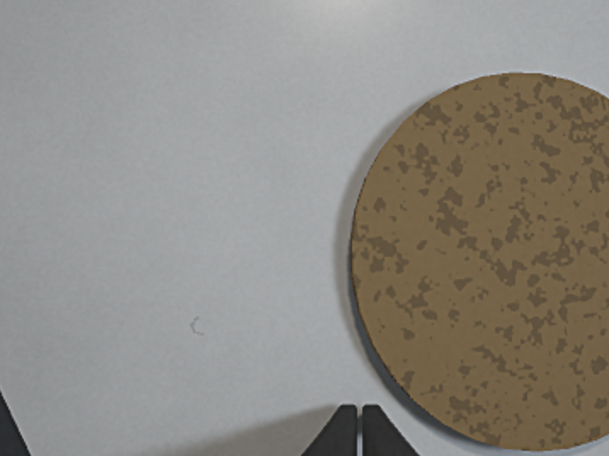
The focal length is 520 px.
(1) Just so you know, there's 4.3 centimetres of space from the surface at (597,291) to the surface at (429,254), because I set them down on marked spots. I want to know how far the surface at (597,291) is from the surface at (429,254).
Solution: Straight line: 4.3 centimetres.
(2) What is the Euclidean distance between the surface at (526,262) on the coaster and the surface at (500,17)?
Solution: Straight line: 6.3 centimetres.
